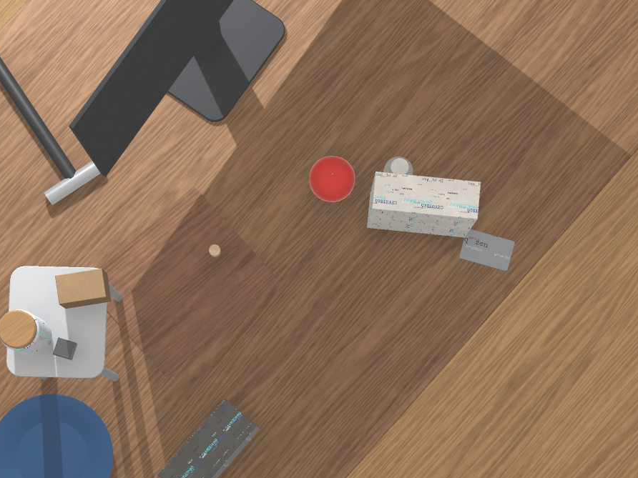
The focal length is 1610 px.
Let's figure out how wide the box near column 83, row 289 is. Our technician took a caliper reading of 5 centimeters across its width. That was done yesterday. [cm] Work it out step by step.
Real size ≈ 5.0 cm (given)
So the width is 5.0 cm.
